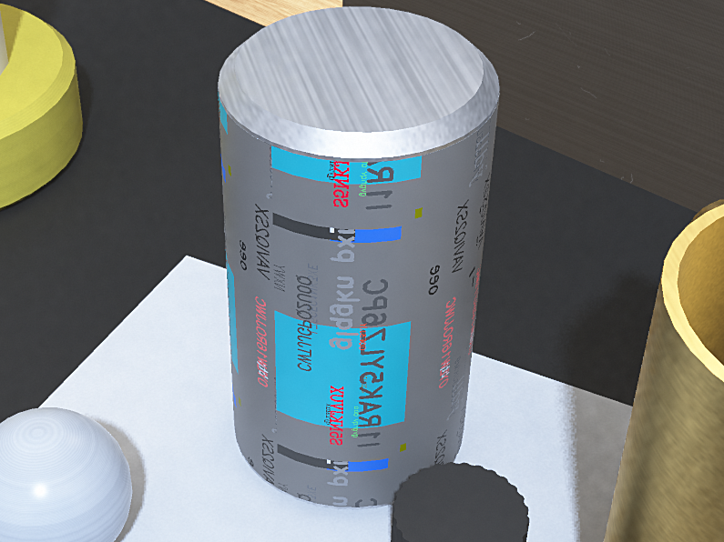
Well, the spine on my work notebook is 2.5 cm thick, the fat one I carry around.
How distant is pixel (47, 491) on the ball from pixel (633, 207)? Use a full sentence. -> Pixel (47, 491) on the ball and pixel (633, 207) are 25 cm apart.
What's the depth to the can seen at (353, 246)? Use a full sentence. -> Relative to the camera, the can seen at (353, 246) sits at a depth of 30.5 cm.
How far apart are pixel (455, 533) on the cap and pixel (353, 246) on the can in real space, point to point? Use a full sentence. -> The vector from pixel (455, 533) on the cap to pixel (353, 246) on the can has a length of 7.8 cm.
